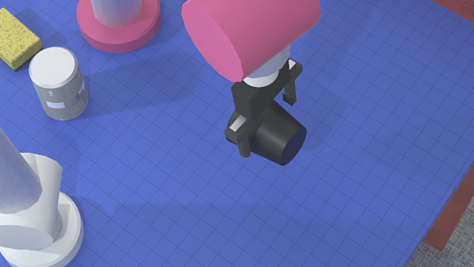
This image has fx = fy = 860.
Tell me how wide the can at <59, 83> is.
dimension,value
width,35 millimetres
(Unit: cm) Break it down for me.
Actual span: about 3.5 cm (given)
So the width is 3.5 cm.
